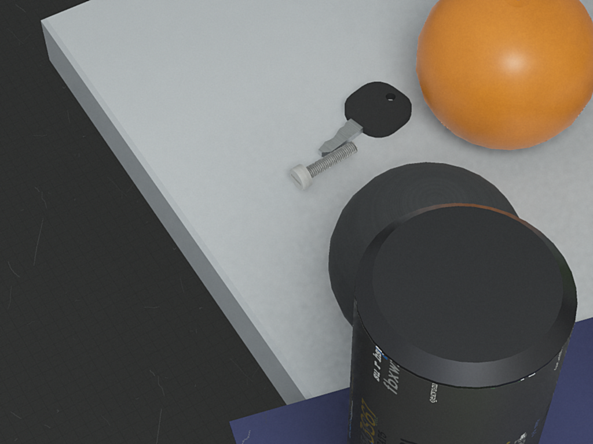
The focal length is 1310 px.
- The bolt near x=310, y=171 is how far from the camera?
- About 49.7 cm.
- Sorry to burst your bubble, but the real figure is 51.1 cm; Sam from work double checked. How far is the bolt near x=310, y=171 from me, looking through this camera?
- 51.1 cm.
